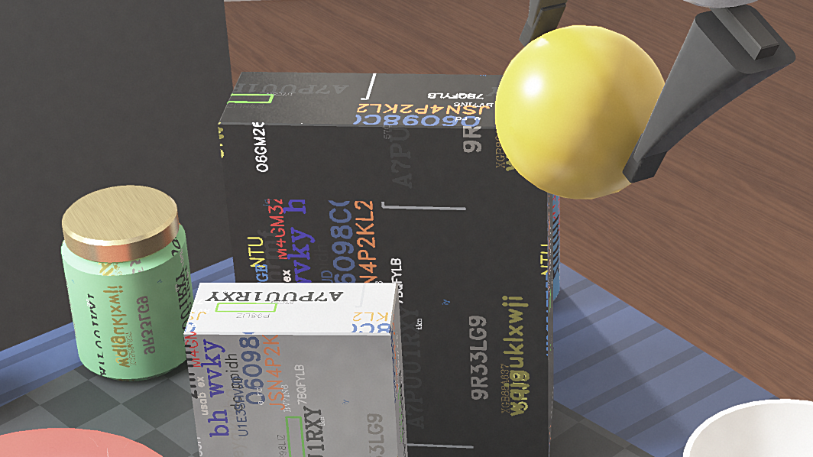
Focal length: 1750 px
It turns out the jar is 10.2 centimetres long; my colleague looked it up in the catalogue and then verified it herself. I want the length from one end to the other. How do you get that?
Physical size ≈ 10.2 cm (from the question)
No estimate is needed, so the answer is 10.2 cm.
